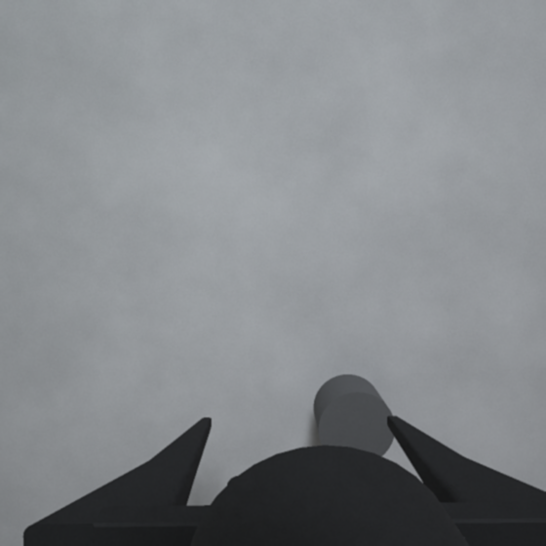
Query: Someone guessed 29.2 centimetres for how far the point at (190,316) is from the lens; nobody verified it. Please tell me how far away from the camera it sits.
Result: ~21.6 centimetres
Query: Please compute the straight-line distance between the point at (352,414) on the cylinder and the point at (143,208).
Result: ~15.5 centimetres
